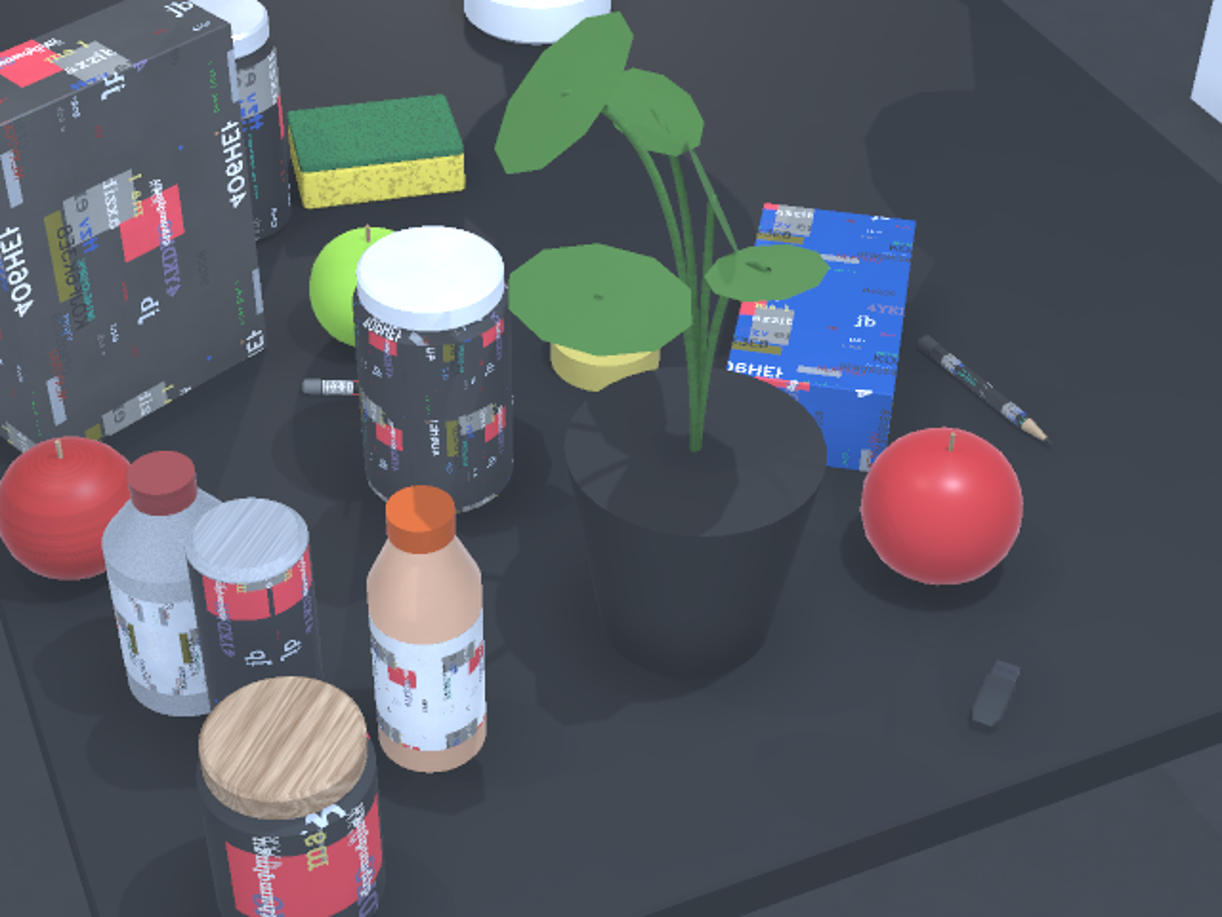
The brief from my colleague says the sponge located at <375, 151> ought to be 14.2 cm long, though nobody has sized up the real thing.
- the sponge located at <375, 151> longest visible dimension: 10.6 cm.
